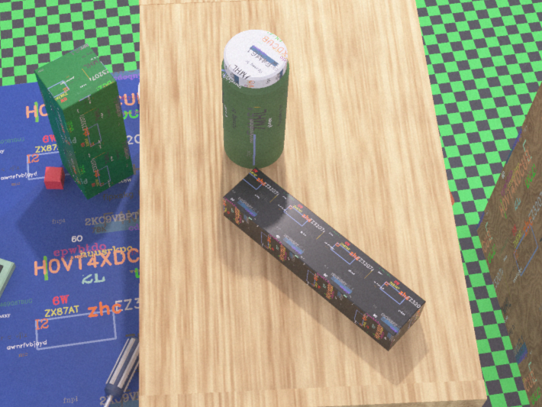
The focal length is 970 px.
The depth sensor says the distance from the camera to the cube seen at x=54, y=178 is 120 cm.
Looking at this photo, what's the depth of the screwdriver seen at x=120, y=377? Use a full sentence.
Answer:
The distance between the lens and the screwdriver seen at x=120, y=377 is 107.3 cm.
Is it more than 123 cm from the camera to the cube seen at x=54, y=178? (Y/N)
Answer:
N
